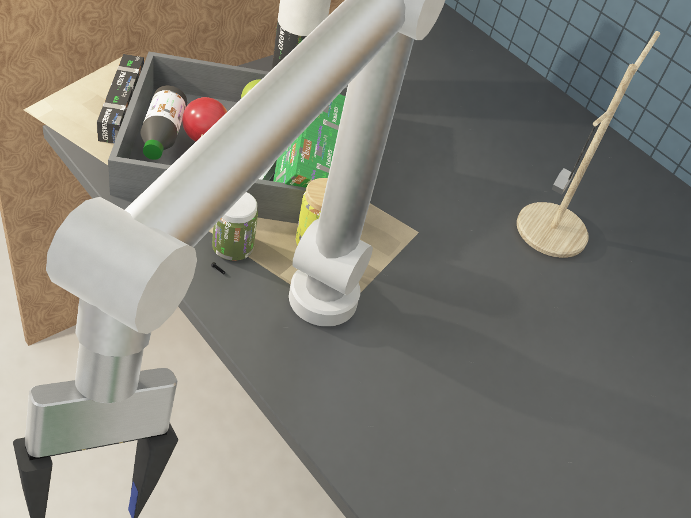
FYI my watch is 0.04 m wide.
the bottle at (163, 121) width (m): 0.06
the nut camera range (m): 1.27
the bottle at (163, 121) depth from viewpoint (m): 1.34
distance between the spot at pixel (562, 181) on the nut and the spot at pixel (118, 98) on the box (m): 0.76
